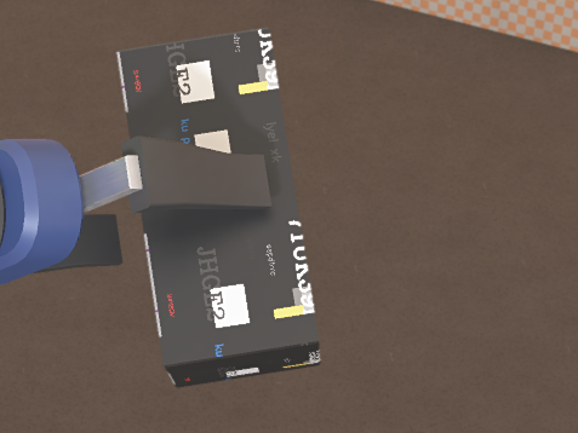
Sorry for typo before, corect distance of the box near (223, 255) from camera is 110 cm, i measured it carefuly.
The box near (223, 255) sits 110 cm from the camera.
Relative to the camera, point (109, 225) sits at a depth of 117 cm.
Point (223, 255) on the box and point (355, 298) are 203 cm apart.
